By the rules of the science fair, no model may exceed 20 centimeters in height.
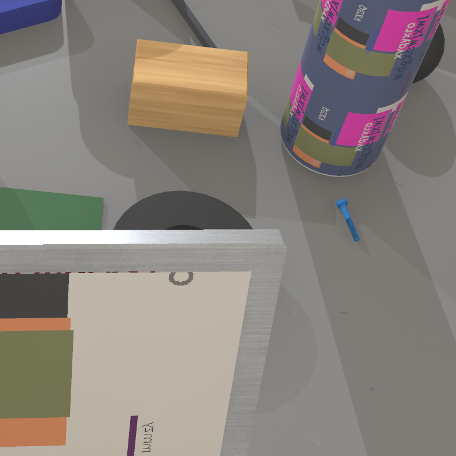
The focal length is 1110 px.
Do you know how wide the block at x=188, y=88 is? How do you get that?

Distance from the camera ≈ 54.2 cm
Edge pixels: (131, 81), (248, 95)
Span in pixels = √((248 - 131)² + (95 - 81)²) = 118 px
Actual span = distance from the camera × span in pixels / focal length = 54.2 × 118 / 1110 = 5.8 cm
